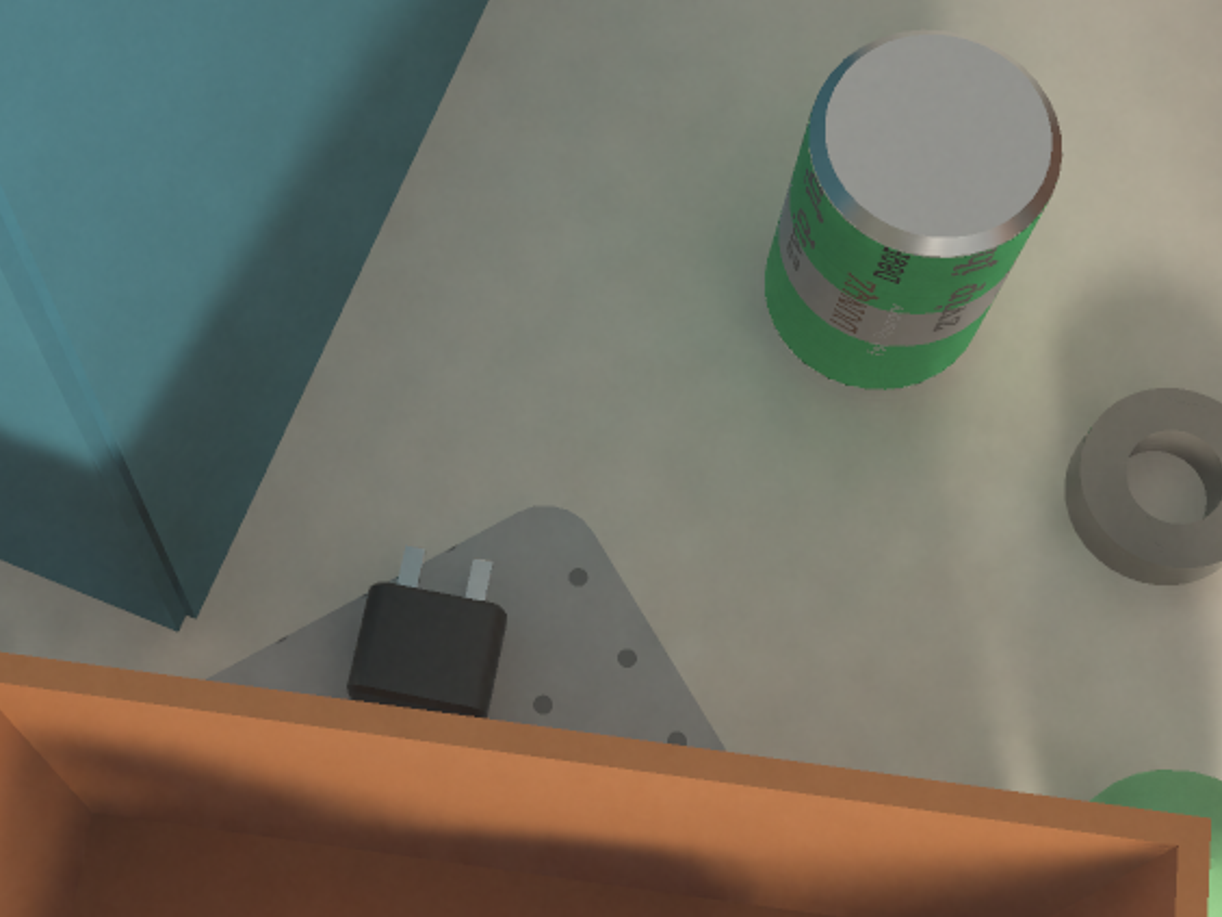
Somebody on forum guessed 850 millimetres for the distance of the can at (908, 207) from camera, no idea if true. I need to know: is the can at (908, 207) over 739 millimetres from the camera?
No
